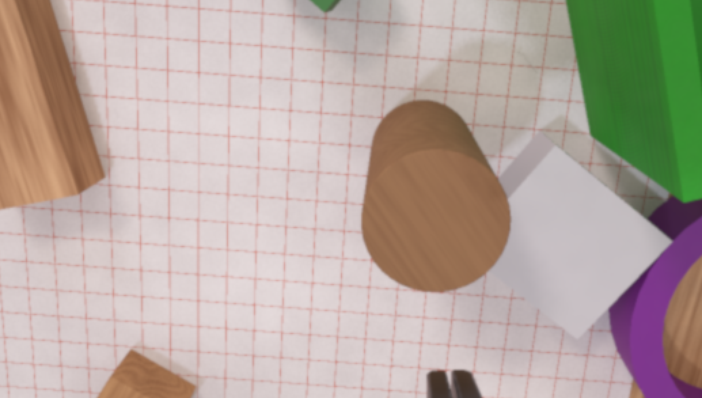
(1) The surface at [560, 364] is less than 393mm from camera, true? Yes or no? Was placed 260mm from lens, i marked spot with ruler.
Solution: Yes.
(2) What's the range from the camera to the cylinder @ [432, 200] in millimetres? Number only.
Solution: 162
